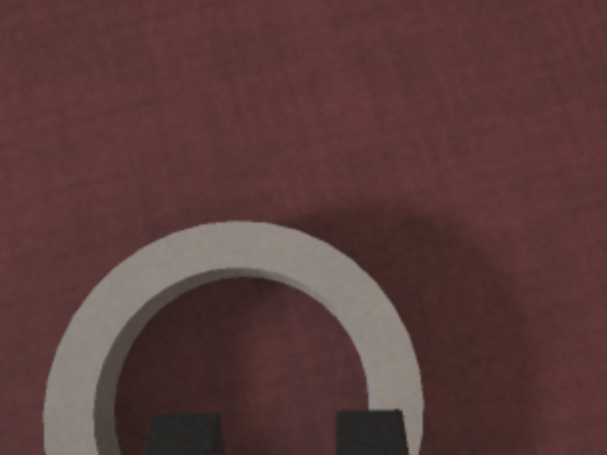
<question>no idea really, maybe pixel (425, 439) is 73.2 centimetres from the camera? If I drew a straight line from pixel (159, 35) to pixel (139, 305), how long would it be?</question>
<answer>about 9.4 centimetres</answer>
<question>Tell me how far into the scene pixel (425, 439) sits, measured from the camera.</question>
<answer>about 24.2 centimetres</answer>
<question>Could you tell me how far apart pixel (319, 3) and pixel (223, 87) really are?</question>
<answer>about 4.4 centimetres</answer>
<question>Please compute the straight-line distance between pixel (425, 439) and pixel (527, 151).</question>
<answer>about 9.7 centimetres</answer>
